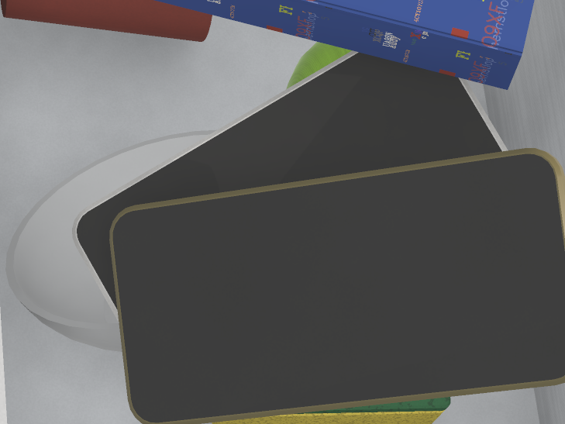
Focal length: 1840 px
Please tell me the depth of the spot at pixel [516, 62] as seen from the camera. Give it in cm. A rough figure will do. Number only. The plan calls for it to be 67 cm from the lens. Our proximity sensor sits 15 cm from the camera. 60
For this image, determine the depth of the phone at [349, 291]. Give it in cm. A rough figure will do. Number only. 60
